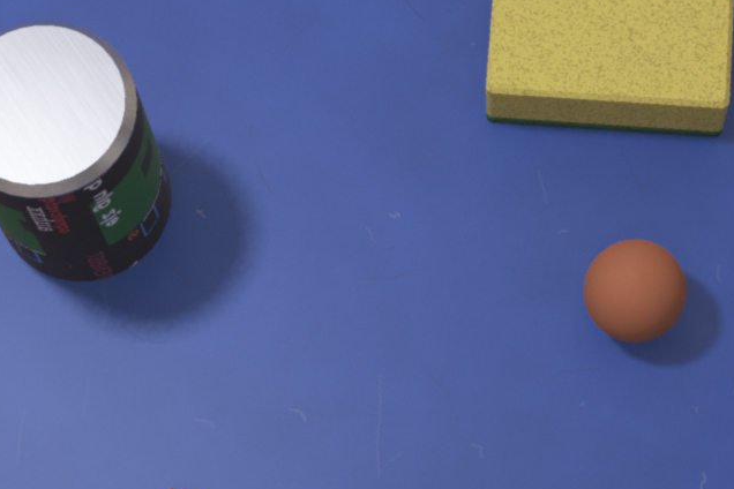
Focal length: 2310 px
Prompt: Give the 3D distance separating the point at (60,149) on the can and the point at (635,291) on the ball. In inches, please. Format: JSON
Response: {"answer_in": 9.3}

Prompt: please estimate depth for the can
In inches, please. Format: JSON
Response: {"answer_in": 34.8}

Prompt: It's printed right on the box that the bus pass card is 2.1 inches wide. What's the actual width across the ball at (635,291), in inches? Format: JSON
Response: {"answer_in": 1.6}

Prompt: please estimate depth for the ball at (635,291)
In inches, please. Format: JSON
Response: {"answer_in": 36.9}

